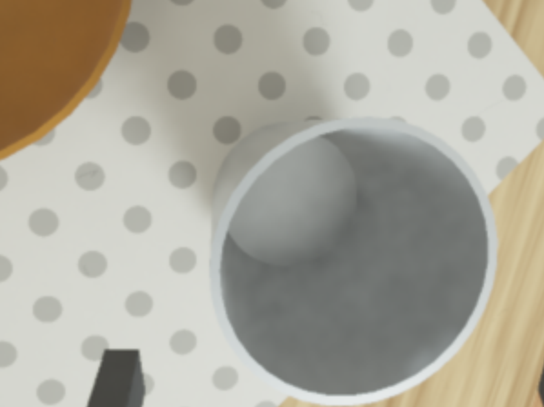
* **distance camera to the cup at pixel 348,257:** 32.4 cm
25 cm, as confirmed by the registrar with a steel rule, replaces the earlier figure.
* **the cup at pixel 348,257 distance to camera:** 25 cm
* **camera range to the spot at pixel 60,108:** 20.7 cm
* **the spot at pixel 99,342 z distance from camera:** 25.4 cm
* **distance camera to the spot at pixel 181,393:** 26.4 cm
